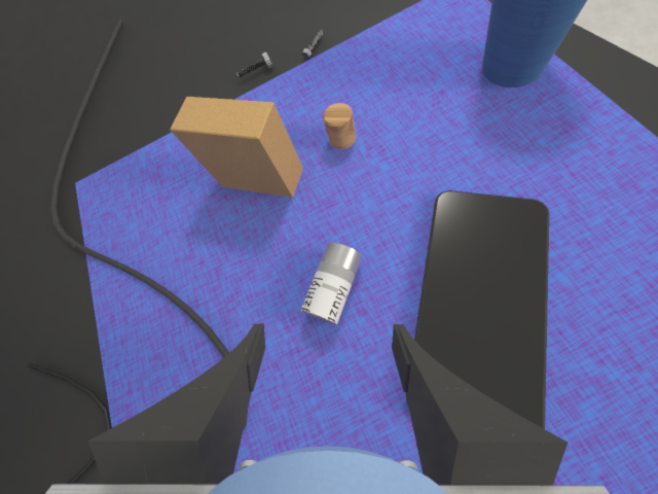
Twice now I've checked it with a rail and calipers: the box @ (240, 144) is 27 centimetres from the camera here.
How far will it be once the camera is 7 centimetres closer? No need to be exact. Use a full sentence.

It works out to 20 centimetres.

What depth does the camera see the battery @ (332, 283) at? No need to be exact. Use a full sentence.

Relative to the camera, the battery @ (332, 283) sits at a depth of 27 centimetres.

